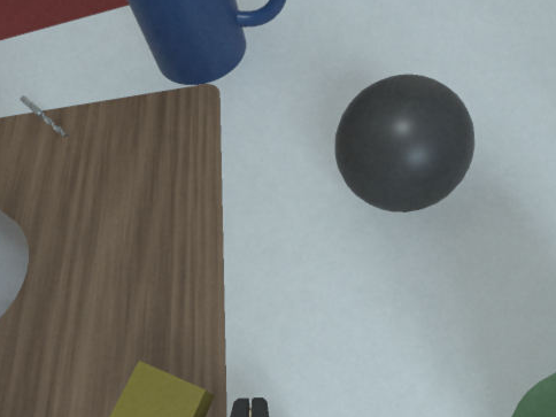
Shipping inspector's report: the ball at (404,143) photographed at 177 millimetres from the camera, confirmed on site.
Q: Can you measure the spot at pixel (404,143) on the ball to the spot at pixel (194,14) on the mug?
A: 130 millimetres
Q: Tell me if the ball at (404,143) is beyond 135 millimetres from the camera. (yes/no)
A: yes
